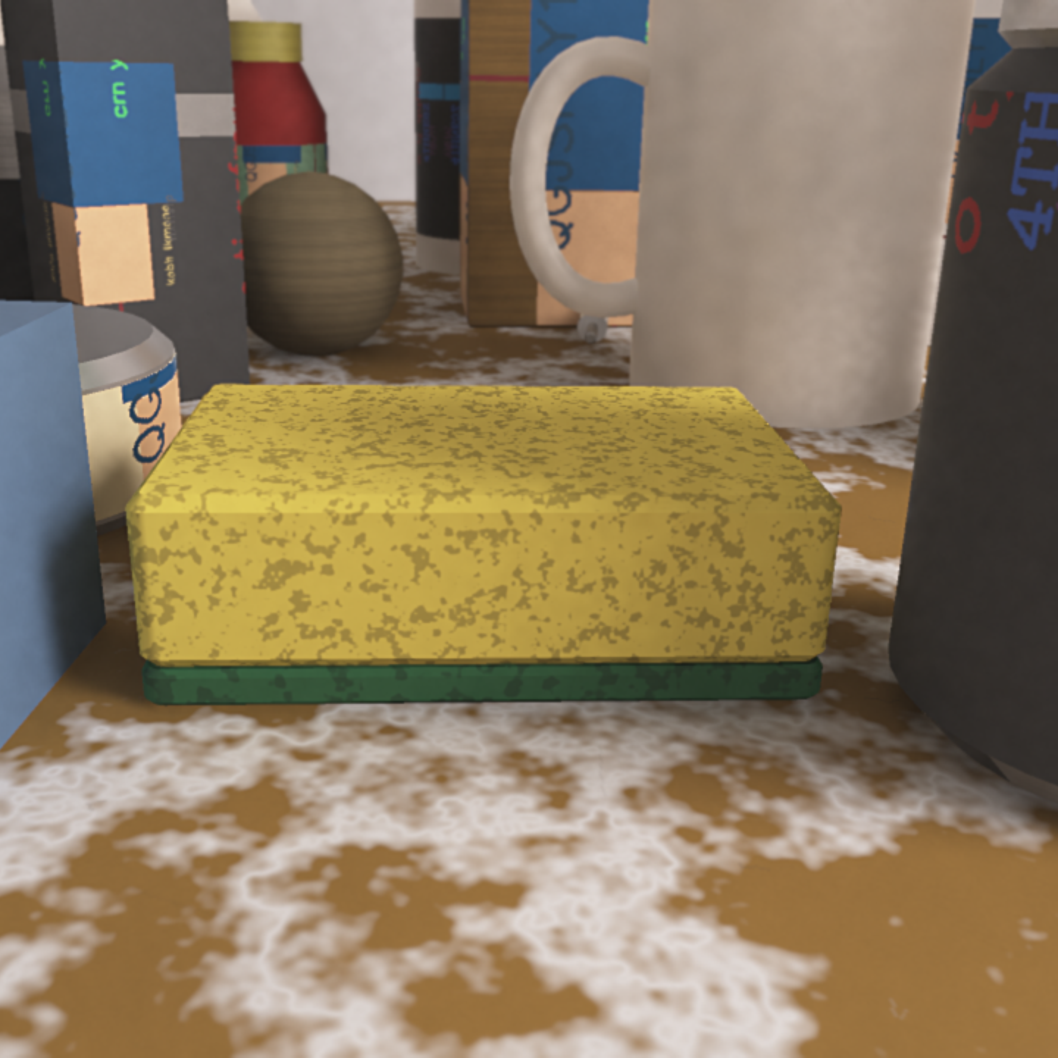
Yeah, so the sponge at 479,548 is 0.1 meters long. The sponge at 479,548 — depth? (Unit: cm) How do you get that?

Real size = 10.0 cm (your figure)
Edge pixels: (130, 545), (836, 545)
Size in the image = 836 - 130 = 706 px
Focal length: about 1240 px
Distance = focal length * real size / size in the image = 1240 * 10.0 / 706 = 17.6 cm
